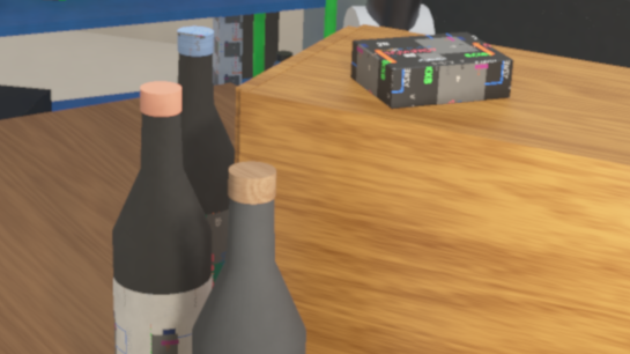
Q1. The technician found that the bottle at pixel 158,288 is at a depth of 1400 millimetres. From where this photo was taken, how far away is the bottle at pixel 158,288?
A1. 1400 millimetres

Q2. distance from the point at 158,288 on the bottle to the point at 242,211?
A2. 258 millimetres

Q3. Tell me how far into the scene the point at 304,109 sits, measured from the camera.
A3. 1254 millimetres

